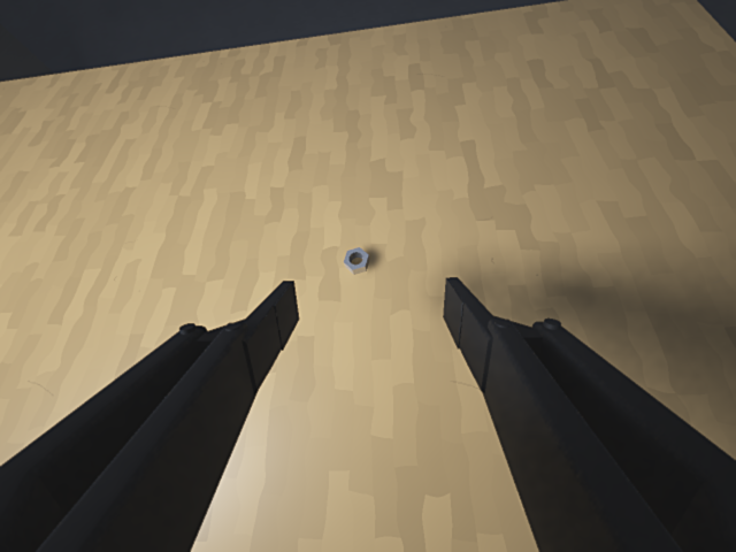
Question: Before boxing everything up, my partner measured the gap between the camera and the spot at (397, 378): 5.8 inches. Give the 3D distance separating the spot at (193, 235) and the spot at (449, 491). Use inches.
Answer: 8.9 inches

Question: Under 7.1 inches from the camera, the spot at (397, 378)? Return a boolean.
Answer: true

